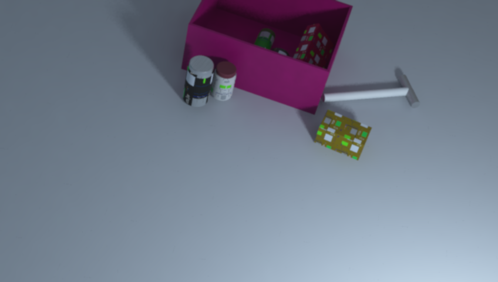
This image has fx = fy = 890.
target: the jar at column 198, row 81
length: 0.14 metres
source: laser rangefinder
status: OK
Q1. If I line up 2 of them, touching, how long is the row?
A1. 0.28 metres.

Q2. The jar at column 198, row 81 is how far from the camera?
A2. 2.27 metres.

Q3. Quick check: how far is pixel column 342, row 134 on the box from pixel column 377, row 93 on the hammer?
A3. 0.24 metres.

